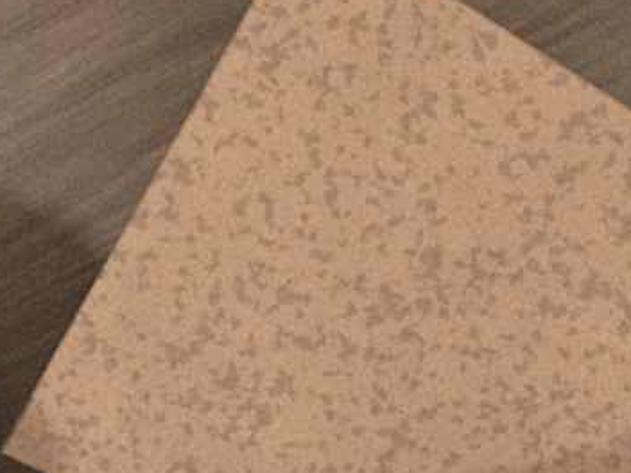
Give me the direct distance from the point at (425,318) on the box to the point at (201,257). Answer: 42mm
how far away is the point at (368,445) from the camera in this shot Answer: 153mm
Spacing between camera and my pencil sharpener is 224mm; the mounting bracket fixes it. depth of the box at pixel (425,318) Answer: 147mm
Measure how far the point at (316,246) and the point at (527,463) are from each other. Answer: 59mm
